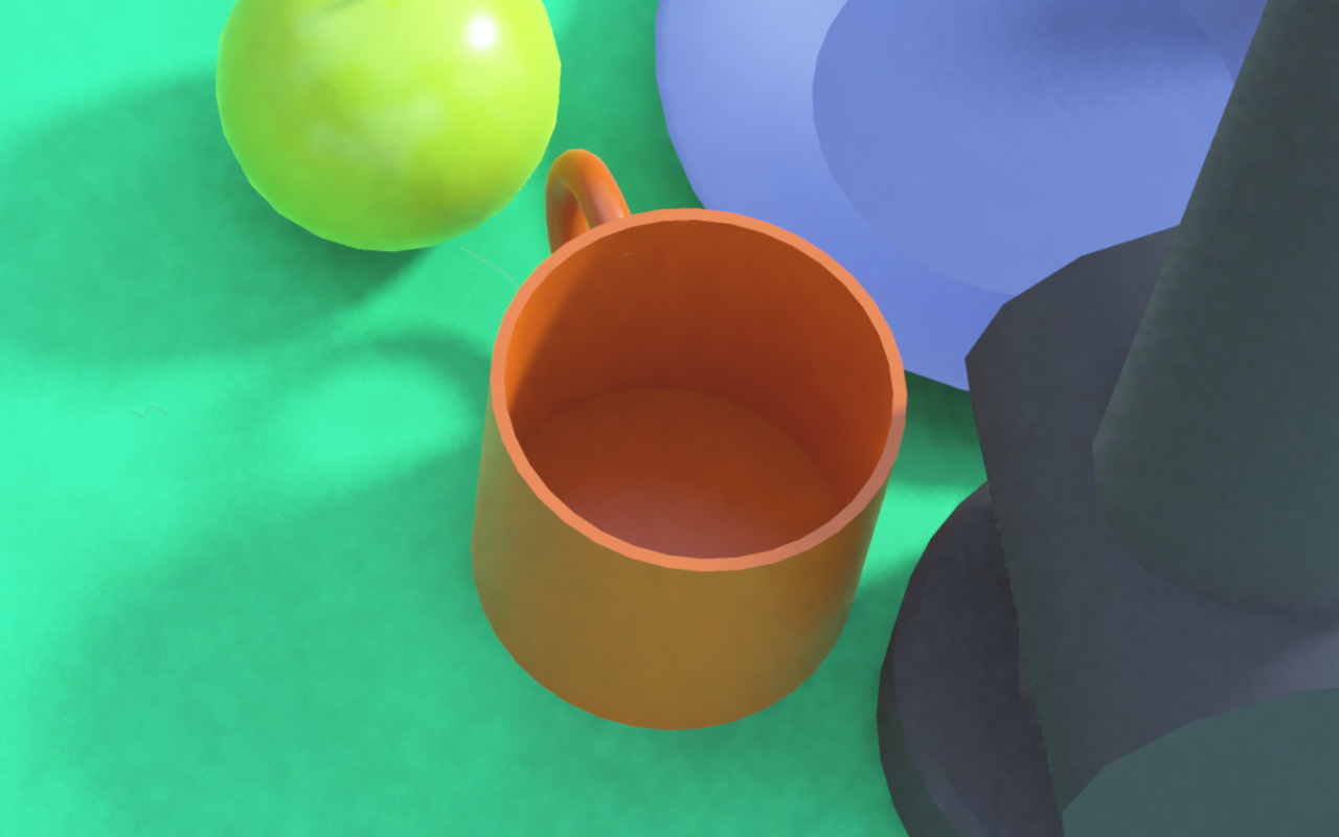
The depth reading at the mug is 94.8 centimeters.
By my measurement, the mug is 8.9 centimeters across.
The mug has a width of 8.9 centimeters.
